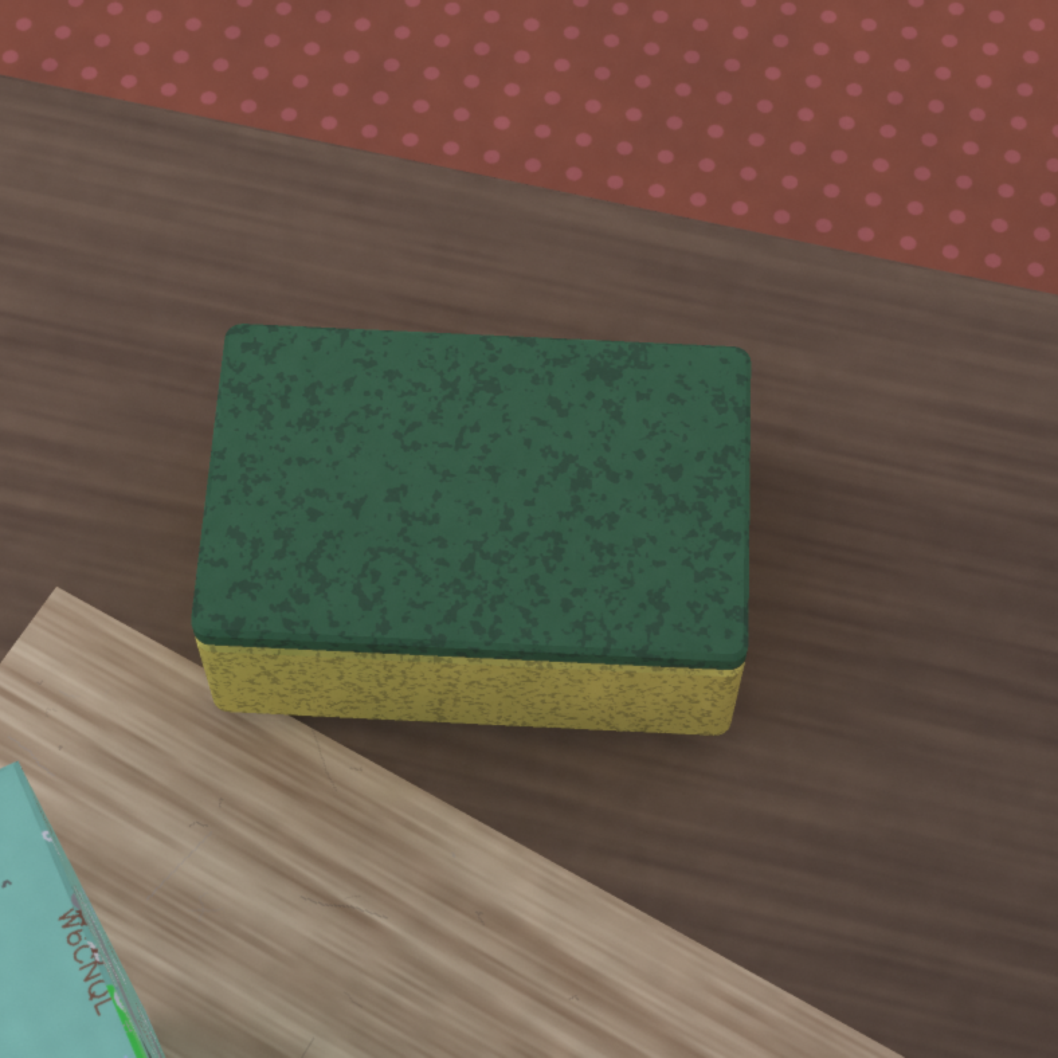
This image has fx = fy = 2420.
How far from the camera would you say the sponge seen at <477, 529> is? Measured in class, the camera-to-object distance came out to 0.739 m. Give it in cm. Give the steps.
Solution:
Depth: about 73.9 cm (your figure)
No estimate is needed, so the answer is 73.9 cm.
